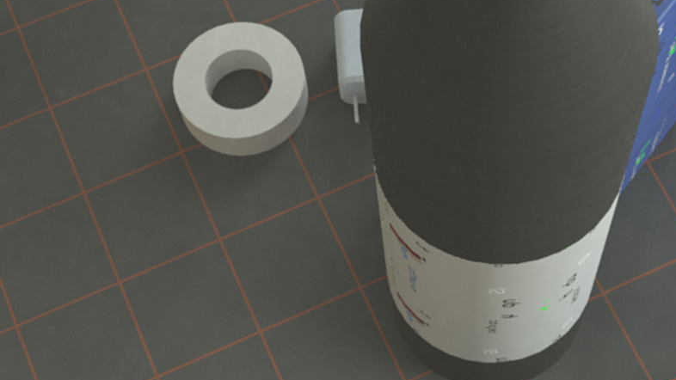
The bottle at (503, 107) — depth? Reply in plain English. 369 mm or so.
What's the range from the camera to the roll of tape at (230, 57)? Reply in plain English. Approximately 646 mm.
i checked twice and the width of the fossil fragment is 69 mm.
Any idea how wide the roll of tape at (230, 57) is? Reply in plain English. It measures about 60 mm.
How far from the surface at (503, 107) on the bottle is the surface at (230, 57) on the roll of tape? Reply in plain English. approx 304 mm
